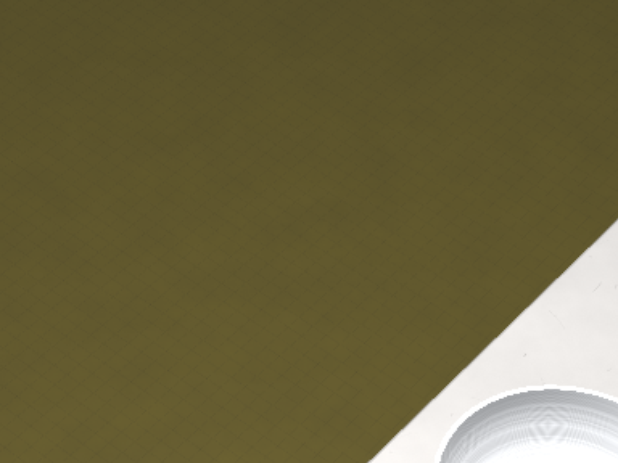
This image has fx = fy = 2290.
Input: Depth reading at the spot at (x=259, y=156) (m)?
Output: Approx. 2.71 m
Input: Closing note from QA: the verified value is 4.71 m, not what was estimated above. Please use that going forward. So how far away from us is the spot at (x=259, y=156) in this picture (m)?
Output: 4.71 m
